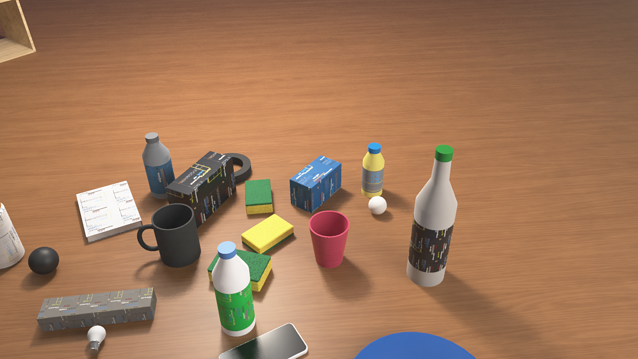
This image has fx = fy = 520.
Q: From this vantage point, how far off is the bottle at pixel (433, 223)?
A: approximately 934 millimeters
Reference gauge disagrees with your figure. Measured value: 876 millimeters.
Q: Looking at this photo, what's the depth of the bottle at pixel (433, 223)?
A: 876 millimeters
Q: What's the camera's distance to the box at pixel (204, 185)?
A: approximately 1087 millimeters
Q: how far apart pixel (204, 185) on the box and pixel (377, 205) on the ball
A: approximately 371 millimeters
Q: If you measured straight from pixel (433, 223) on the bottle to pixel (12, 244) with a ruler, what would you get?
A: approximately 800 millimeters
